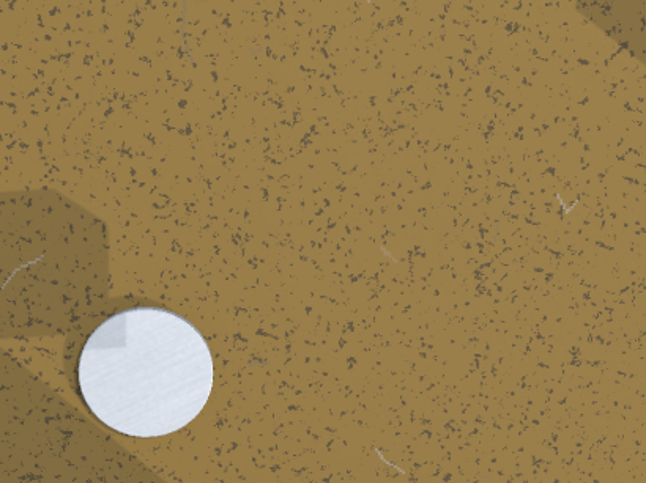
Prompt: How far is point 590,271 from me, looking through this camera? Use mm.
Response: 146 mm.

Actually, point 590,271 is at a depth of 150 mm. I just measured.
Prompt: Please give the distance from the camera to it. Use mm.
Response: 150 mm.

